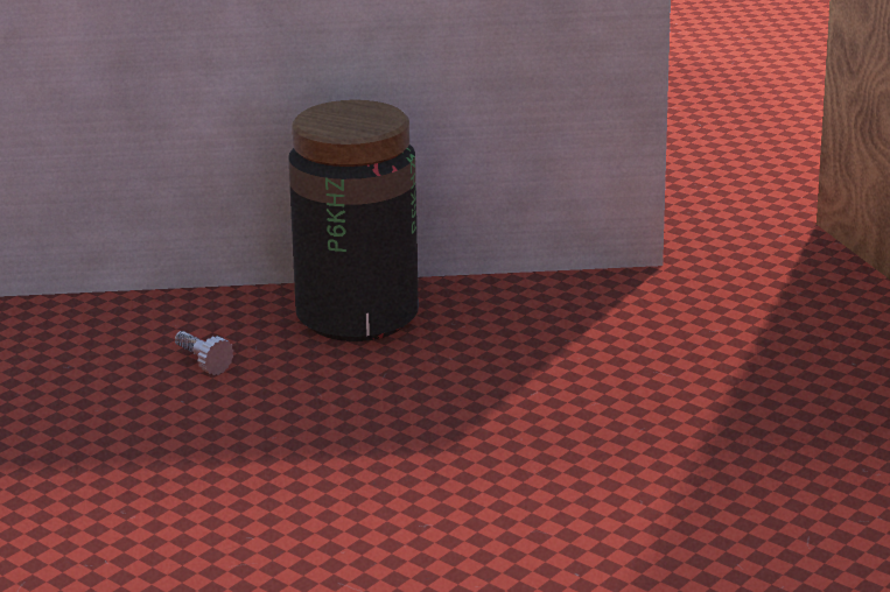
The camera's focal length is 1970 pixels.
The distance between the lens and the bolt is 100 cm.
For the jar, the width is 6.4 cm.
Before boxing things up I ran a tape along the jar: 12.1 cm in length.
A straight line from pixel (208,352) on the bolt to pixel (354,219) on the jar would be 9.6 cm long.
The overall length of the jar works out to 12.1 cm.
